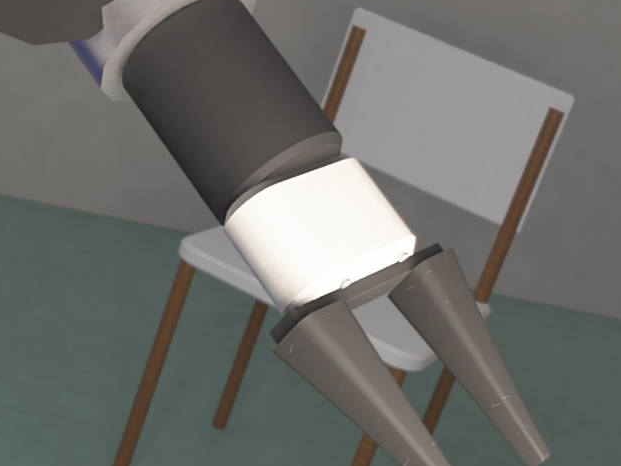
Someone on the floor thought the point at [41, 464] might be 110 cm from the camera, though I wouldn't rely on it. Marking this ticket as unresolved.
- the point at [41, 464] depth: 222 cm
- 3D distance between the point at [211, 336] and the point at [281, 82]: 248 cm
